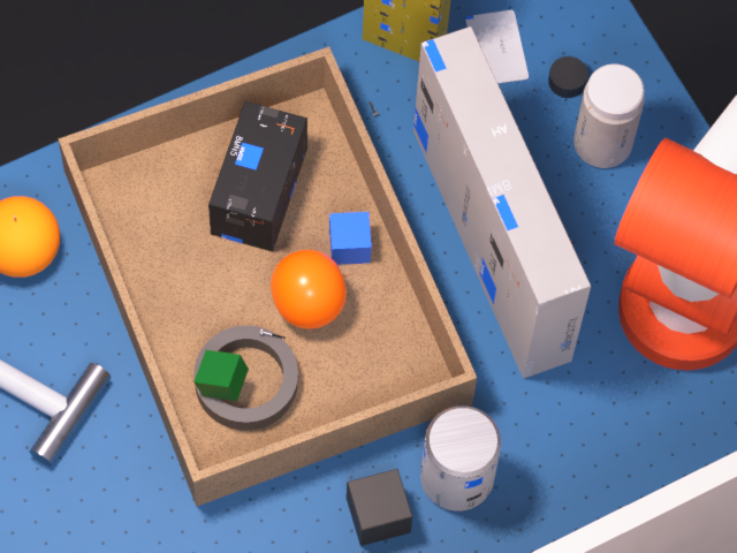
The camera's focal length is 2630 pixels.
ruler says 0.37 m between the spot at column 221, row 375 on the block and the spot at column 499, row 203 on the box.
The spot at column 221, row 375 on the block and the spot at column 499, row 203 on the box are 0.37 m apart.
